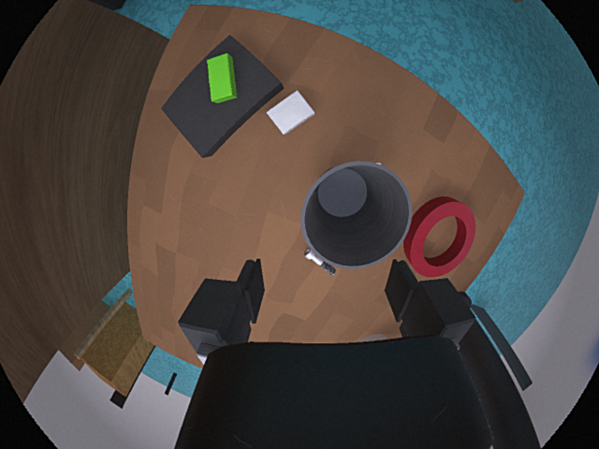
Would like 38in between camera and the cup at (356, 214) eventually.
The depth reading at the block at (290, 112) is 7.2in.
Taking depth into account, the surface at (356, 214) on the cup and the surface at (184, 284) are 11.6in apart.
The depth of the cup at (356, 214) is 9.2in.
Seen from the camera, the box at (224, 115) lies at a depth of 7in.
